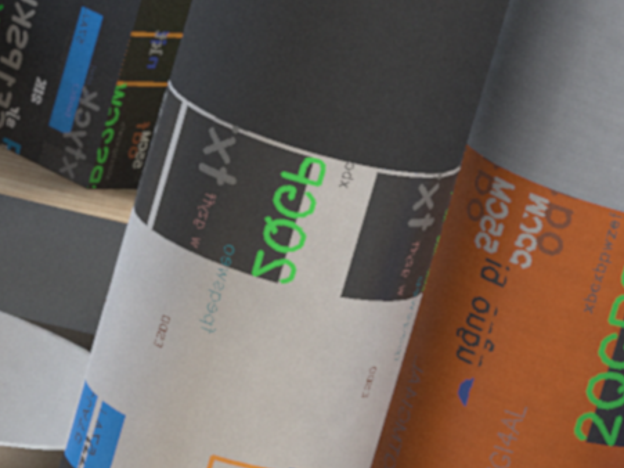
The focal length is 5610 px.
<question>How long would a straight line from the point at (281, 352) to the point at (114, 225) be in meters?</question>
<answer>The point at (281, 352) and the point at (114, 225) are 0.47 m apart.</answer>
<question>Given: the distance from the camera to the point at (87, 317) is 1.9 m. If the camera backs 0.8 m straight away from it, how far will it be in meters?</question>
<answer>It works out to 2.7 m.</answer>
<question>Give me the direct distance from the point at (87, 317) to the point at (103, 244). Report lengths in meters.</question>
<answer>The Euclidean distance from the point at (87, 317) to the point at (103, 244) measures 0.1 m.</answer>
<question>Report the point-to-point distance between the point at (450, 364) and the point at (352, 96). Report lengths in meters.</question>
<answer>Measured point to point, the point at (450, 364) and the point at (352, 96) are 0.11 m apart.</answer>
